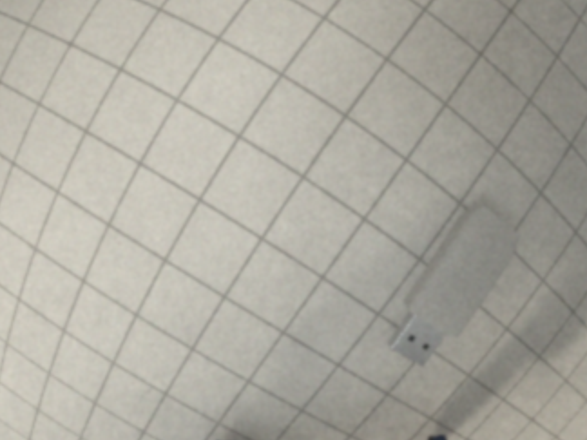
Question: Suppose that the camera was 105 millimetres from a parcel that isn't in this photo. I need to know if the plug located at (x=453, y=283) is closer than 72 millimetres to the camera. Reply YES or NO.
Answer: NO

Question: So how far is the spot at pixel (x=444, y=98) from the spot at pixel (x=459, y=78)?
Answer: approximately 8 millimetres

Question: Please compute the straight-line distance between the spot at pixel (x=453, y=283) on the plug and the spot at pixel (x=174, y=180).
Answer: approximately 77 millimetres

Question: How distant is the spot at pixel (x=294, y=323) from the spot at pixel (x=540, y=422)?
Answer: approximately 102 millimetres

